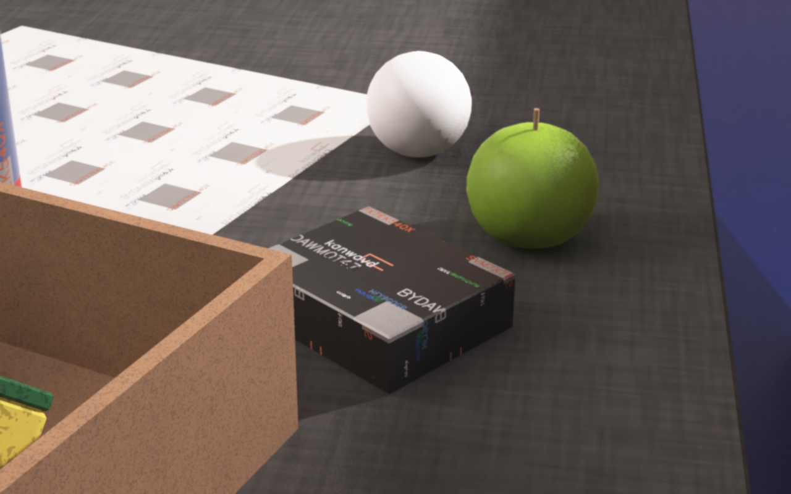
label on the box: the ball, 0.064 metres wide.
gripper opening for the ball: 0.064 metres
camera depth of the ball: 0.808 metres
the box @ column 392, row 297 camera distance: 0.629 metres
